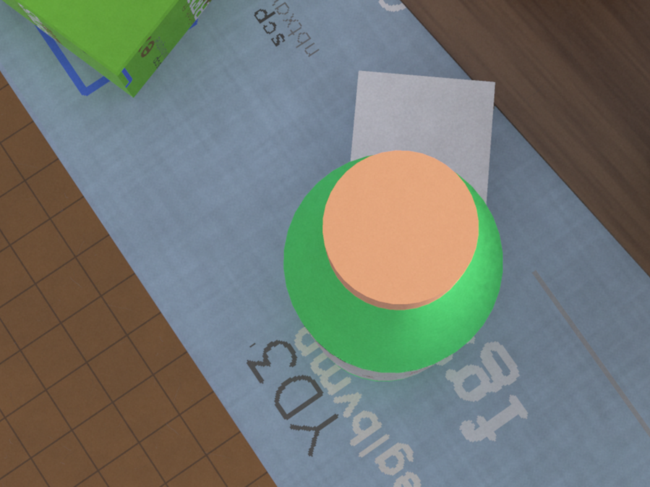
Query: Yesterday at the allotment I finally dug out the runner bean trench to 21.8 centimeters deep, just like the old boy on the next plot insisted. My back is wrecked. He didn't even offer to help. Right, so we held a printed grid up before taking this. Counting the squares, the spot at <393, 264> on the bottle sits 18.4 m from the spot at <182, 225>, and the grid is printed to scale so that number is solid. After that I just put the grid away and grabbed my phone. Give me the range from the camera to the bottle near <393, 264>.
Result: 21.4 centimeters
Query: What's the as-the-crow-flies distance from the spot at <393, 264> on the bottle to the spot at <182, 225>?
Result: 18.4 m can't be right. It looks like about 18.4 centimeters.
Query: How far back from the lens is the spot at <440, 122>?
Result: 36.4 centimeters
